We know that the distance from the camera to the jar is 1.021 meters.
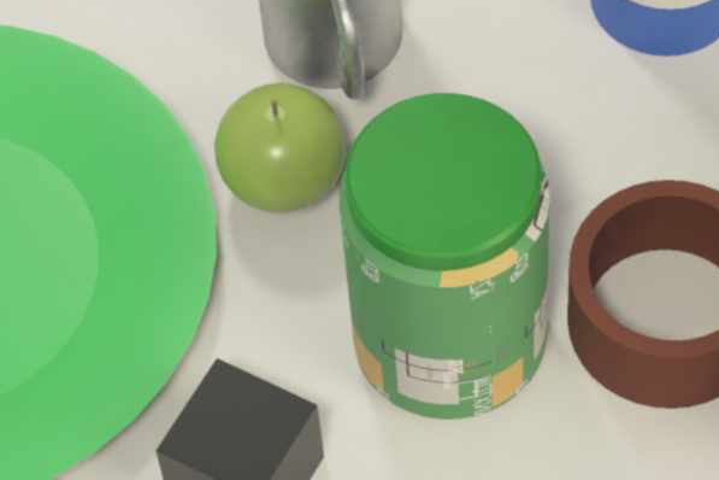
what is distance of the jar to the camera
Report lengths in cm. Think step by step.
Depth ≈ 102.1 cm (as stated)
Answer: 102.1 cm
